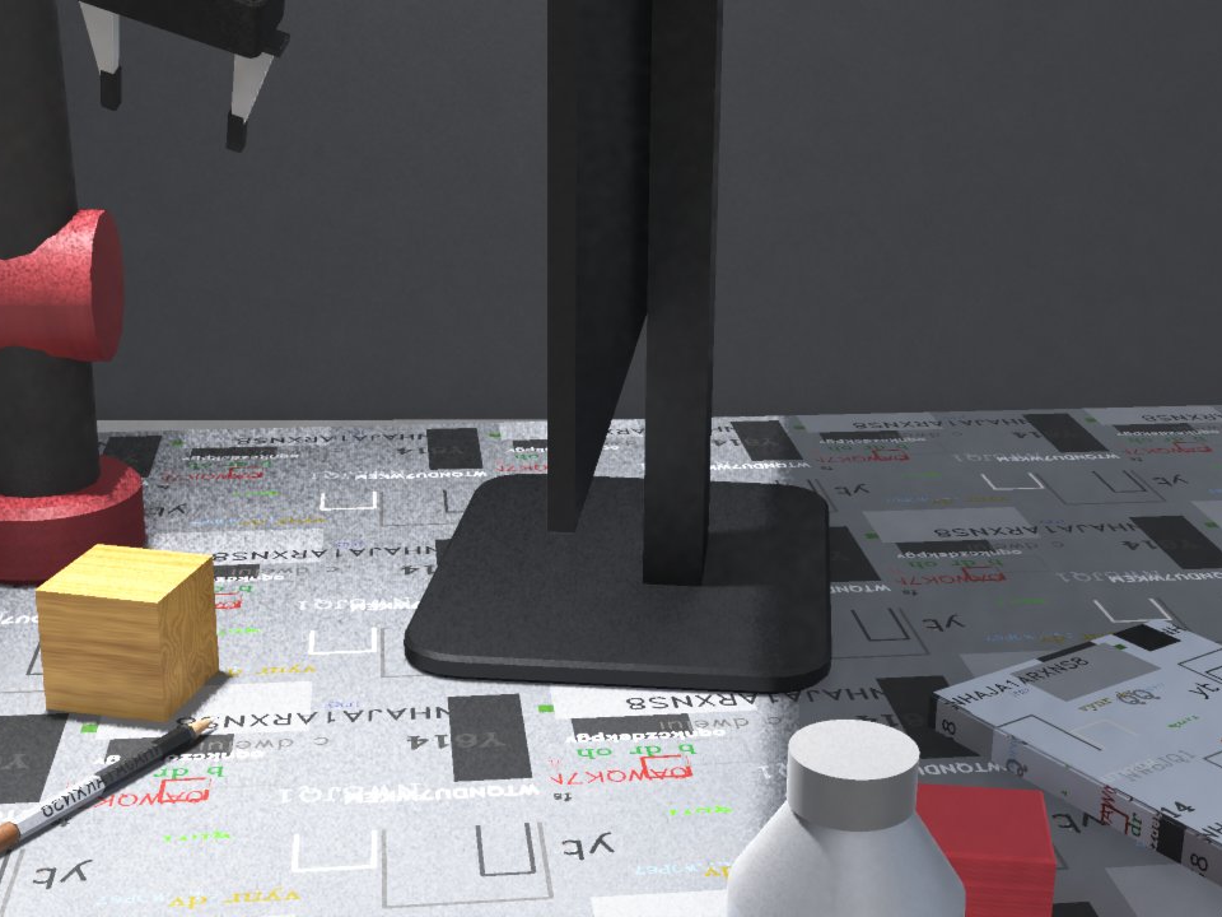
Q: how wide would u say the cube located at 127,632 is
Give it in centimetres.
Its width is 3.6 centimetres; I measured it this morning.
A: 3.6 centimetres
